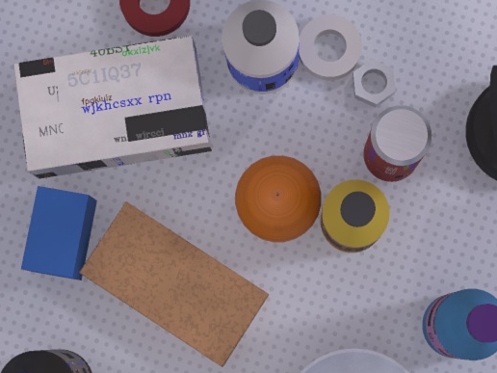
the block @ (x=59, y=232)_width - 0.06m.
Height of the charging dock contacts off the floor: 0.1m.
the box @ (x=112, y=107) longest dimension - 0.17m.
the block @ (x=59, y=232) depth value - 1.25m.
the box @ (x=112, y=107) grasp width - 0.11m.
